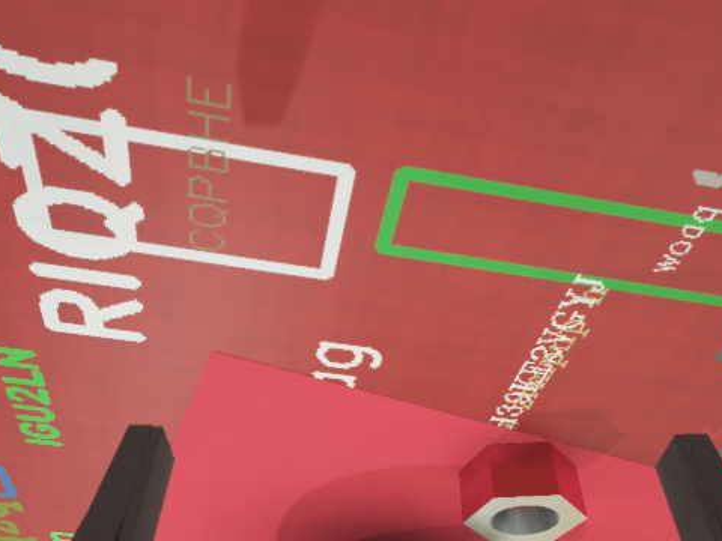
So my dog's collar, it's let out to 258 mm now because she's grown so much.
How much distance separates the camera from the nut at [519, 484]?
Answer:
Around 181 mm.
